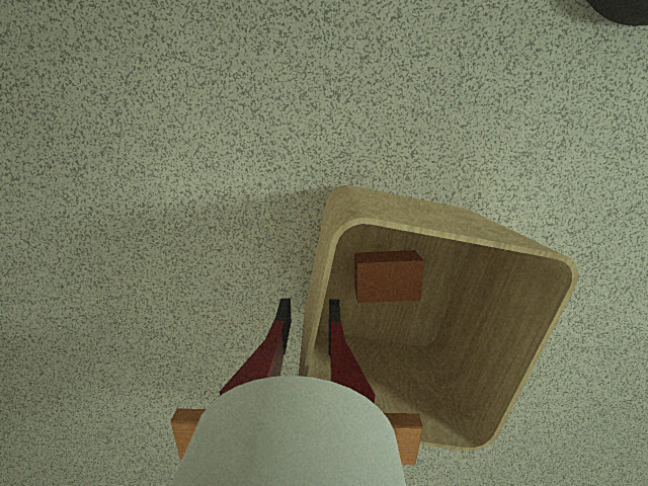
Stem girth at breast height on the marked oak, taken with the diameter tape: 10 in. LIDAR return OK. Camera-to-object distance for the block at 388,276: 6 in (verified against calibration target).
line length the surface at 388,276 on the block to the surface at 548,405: 6 in.
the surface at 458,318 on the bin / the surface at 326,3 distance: 6 in.
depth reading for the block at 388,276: 6 in.
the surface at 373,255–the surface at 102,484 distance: 11 in.
